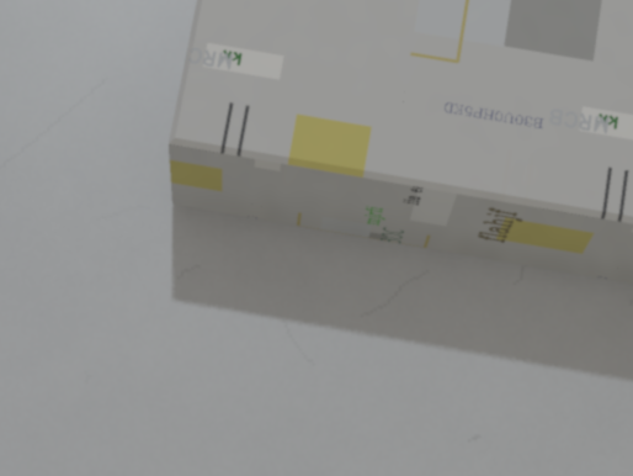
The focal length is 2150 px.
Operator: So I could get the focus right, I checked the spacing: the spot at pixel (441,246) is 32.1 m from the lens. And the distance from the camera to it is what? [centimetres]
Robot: I think there's been a mix-up: it looks like 32.1 cm, not 32.1 m.
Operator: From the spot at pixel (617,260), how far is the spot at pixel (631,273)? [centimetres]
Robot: 0.6 cm
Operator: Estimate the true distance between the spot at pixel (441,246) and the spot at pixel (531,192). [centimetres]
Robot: 2.8 cm
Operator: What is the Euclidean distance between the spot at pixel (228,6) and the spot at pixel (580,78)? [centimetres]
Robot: 5 cm
